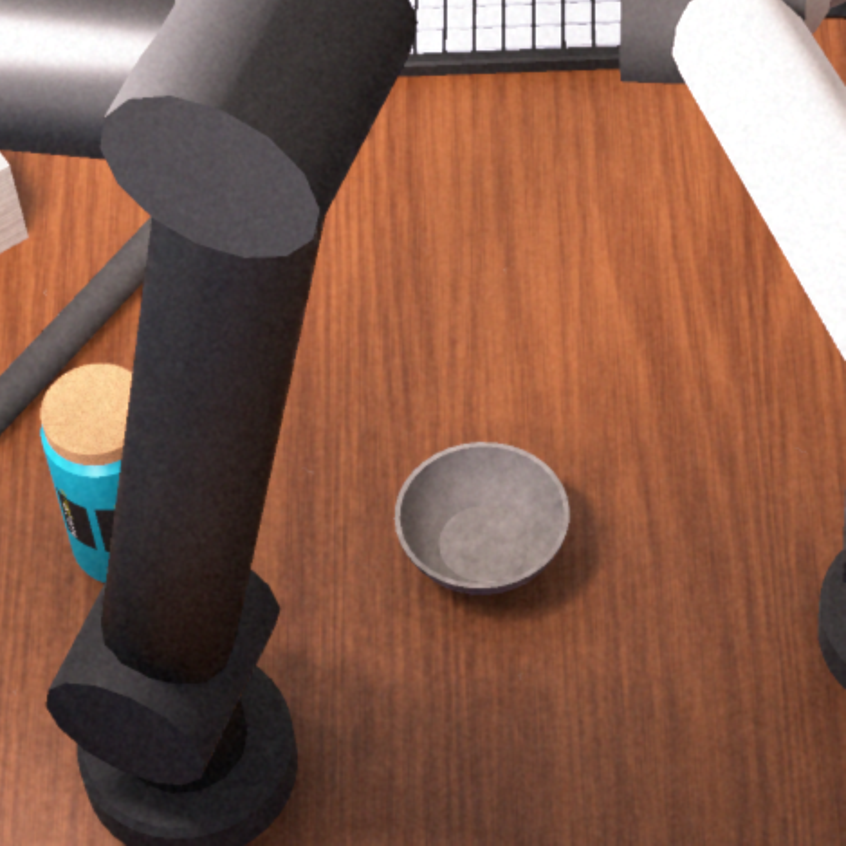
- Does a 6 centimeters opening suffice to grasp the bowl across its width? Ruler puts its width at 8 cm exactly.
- nope
